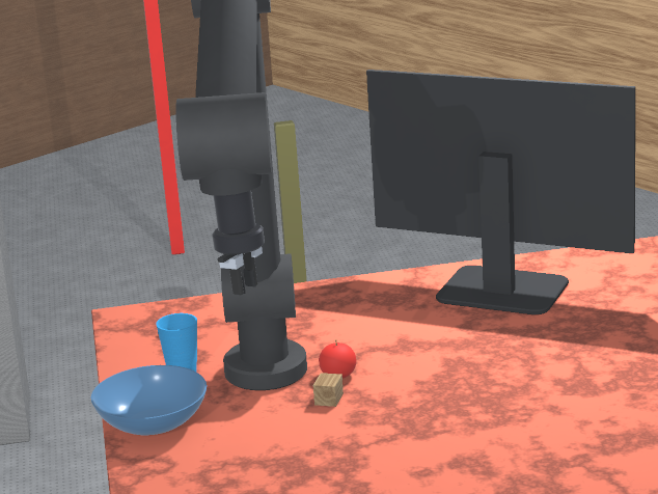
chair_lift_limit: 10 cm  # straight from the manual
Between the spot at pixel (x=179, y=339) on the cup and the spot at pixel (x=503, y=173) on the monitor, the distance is 66 cm.
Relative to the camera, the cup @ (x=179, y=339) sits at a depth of 282 cm.
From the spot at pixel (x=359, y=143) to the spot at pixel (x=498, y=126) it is 353 cm.
